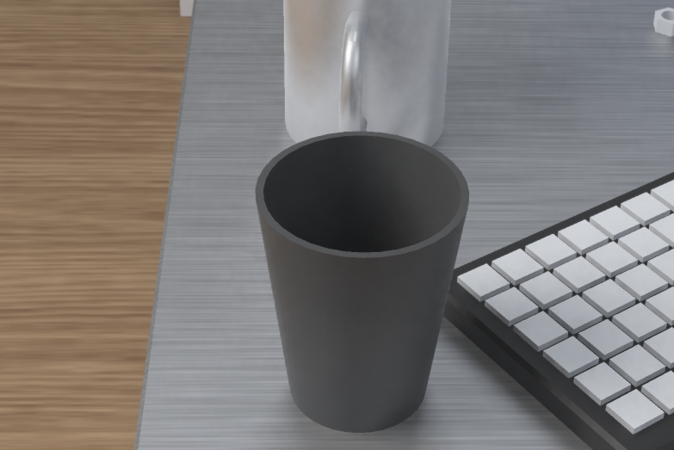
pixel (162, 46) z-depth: 2.09 m.
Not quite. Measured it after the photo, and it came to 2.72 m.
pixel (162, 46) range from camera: 2.72 m.
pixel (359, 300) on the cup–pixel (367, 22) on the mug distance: 0.24 m.
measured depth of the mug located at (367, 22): 0.92 m.
